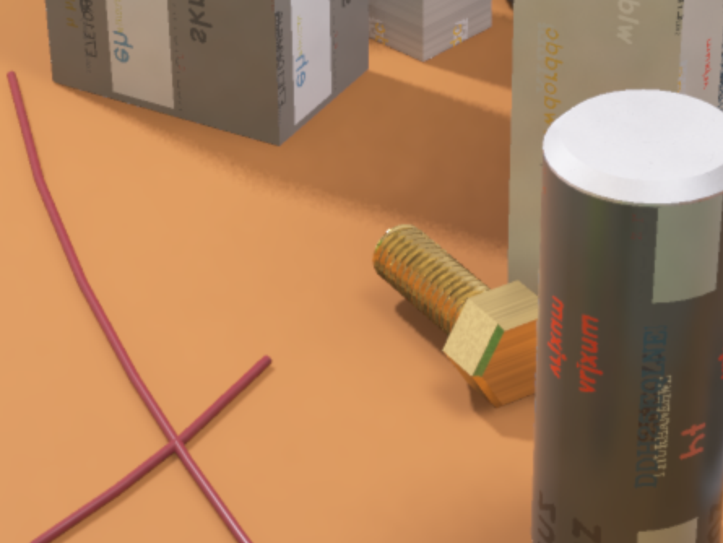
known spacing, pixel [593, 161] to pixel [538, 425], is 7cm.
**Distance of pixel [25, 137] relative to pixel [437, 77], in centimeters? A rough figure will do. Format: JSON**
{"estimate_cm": 12}

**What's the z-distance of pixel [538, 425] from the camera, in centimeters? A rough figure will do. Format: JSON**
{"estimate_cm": 55}

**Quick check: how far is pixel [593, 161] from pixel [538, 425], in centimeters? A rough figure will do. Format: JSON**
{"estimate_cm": 7}

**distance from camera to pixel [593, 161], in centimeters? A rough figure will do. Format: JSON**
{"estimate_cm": 50}

